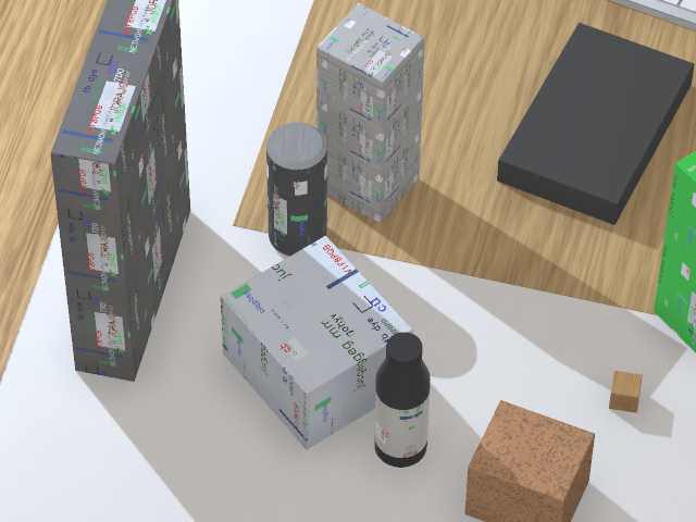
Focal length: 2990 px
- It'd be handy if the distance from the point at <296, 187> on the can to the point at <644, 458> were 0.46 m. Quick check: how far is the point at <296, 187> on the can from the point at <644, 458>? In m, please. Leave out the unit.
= 0.38
